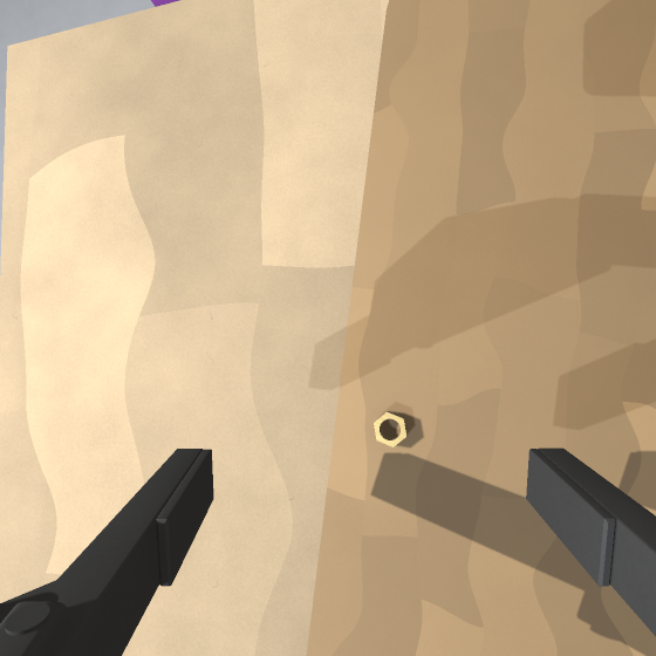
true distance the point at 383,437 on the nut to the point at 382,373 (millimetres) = 21
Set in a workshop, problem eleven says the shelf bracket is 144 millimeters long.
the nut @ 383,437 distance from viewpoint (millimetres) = 143
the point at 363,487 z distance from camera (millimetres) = 146
